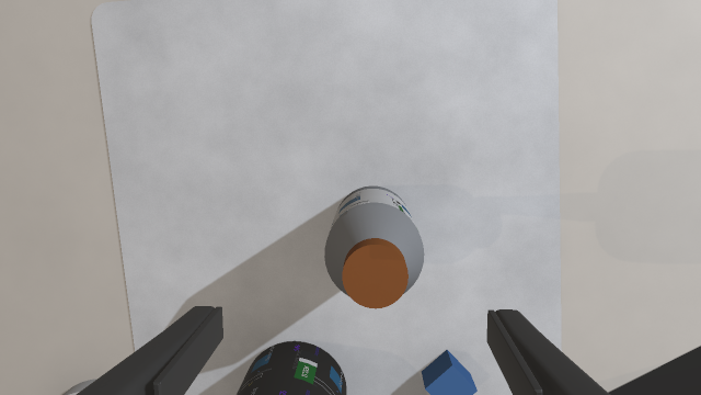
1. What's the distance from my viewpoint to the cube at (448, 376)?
Approximately 13.7in.
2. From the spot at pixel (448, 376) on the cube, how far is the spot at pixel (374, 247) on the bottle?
Approximately 6.3in.
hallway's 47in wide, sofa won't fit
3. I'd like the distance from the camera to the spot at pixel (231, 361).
Approximately 14.9in.
